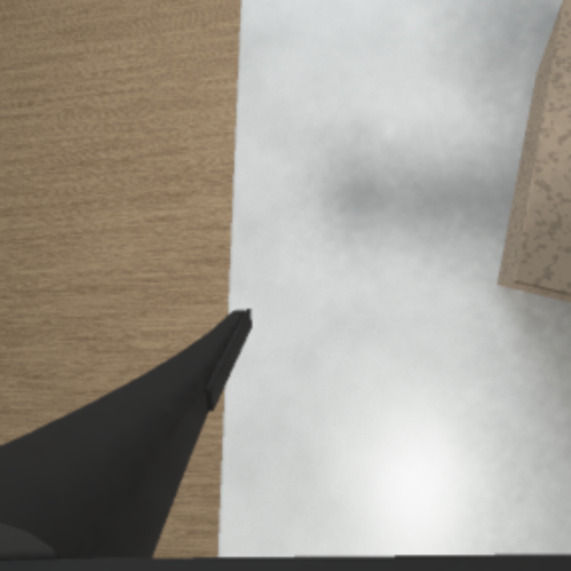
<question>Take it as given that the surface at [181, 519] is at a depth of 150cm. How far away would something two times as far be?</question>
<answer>That would be 300cm.</answer>
